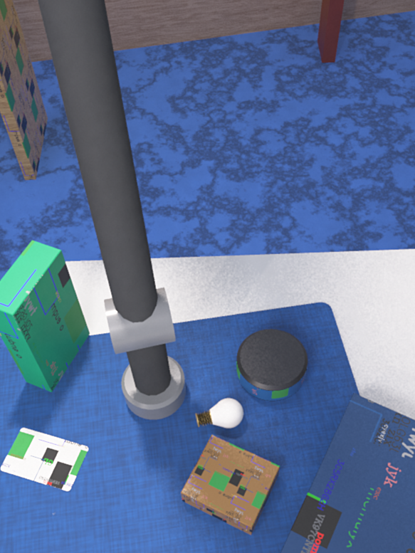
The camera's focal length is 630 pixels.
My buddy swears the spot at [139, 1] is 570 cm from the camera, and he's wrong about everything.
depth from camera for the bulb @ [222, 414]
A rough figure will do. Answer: 71 cm
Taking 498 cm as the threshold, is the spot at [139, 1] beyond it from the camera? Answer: no
